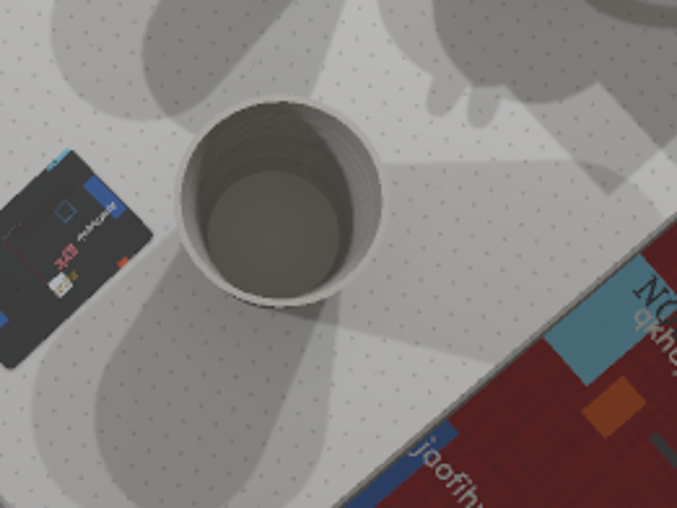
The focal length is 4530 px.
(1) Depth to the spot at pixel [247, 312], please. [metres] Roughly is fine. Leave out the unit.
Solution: 1.9
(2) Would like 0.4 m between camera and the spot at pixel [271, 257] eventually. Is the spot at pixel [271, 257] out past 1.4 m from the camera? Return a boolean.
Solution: true
